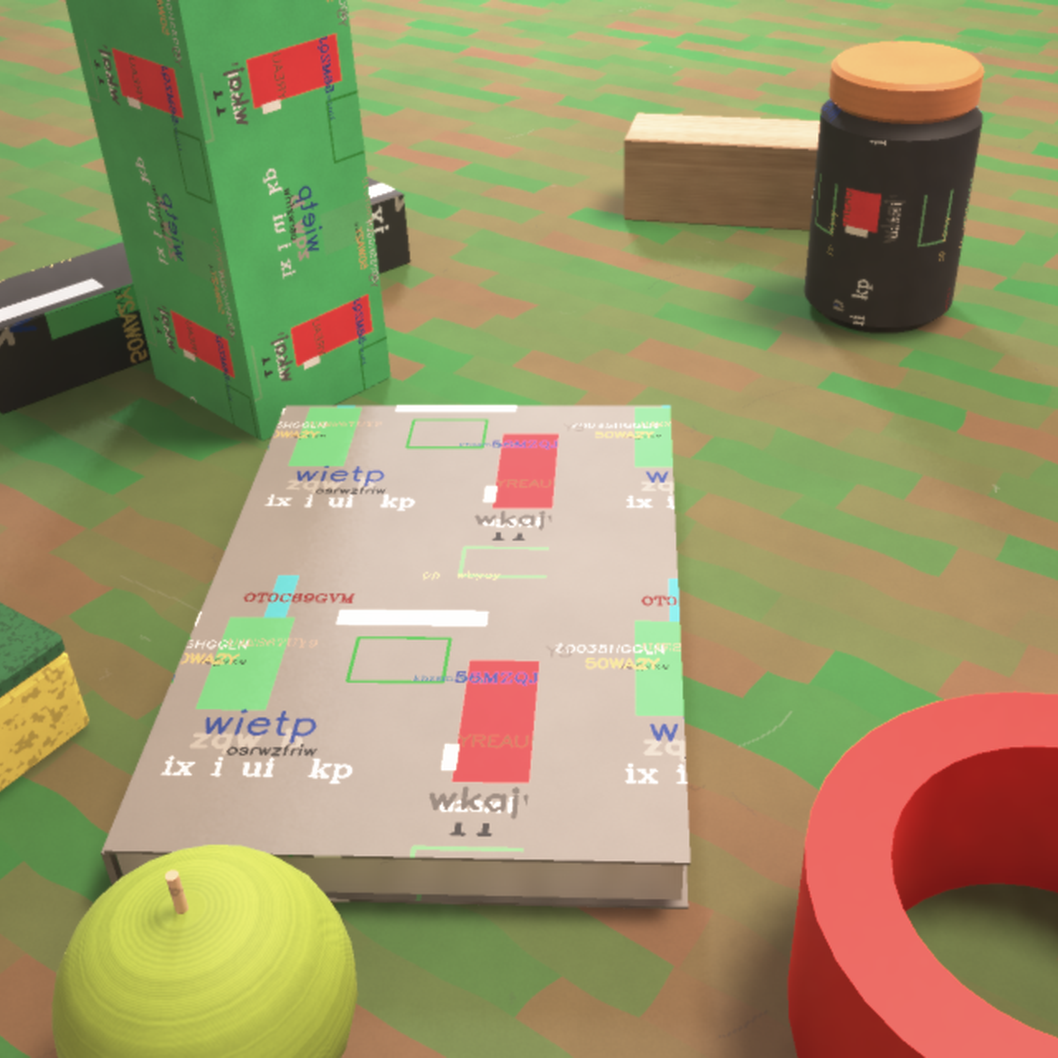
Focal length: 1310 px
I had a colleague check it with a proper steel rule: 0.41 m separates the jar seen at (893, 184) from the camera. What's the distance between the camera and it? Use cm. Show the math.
Distance from the camera = 41.0 cm, as given
So the depth is 41.0 cm.
